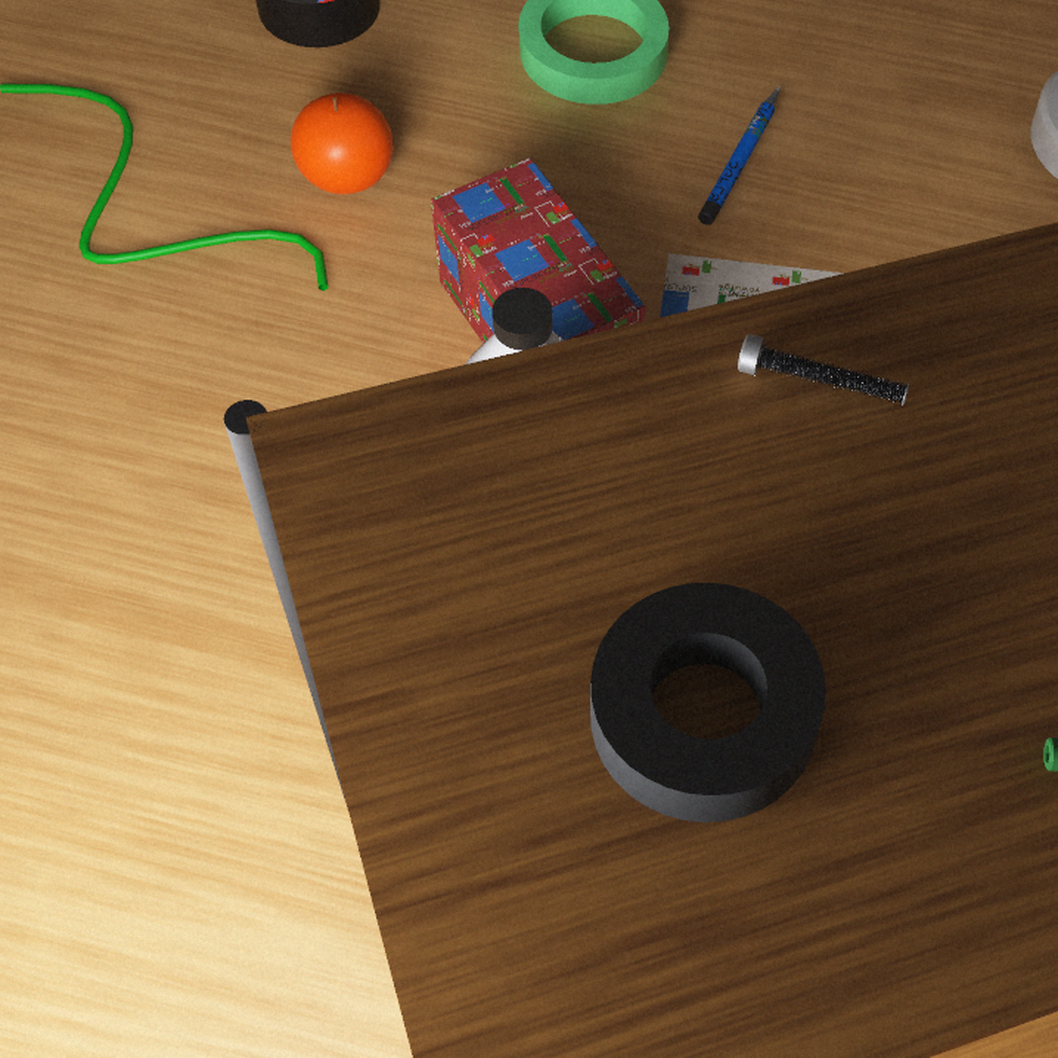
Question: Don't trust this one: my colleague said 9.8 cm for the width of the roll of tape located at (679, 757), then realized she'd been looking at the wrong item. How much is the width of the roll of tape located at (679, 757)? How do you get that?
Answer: Distance ~ 45.5 cm
Edges: (590, 702), (824, 702)
Apparent size = 824 - 590 = 234 px
Focal length ~ 1670 px
Physical size = distance * apparent size / focal length = 45.5 * 234 / 1670 = 6.4 cm
